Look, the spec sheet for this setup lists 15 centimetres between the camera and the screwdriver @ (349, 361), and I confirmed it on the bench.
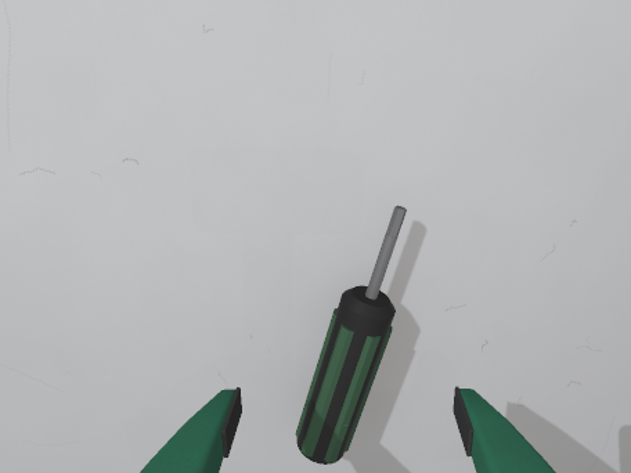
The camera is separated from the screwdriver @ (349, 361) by 15 centimetres.
